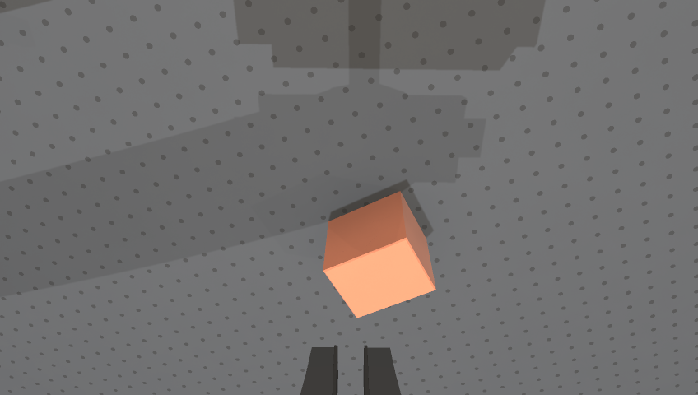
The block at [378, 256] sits 254 millimeters from the camera.
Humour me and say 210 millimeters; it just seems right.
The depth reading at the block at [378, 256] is 254 millimeters.
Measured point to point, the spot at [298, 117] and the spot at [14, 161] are 177 millimeters apart.
